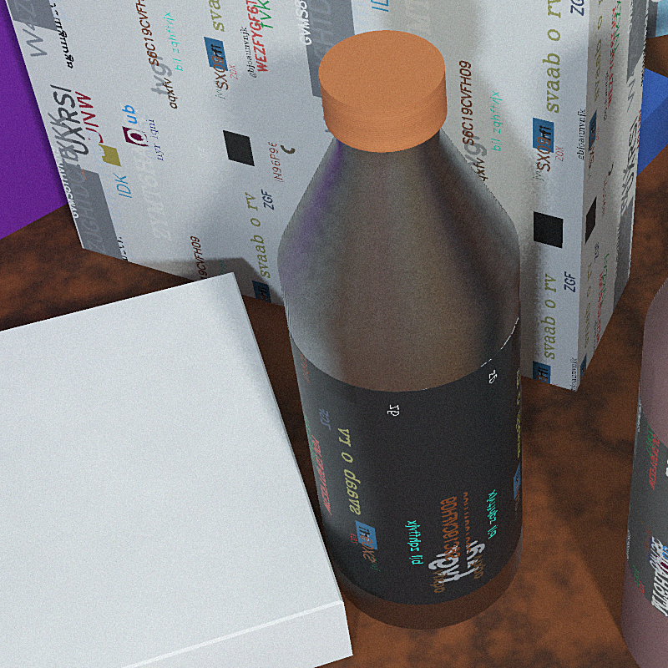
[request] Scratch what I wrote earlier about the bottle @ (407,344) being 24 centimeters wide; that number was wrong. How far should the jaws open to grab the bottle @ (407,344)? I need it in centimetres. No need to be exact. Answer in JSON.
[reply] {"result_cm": 6}
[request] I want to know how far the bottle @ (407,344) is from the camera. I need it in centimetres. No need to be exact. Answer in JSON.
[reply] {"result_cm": 39}
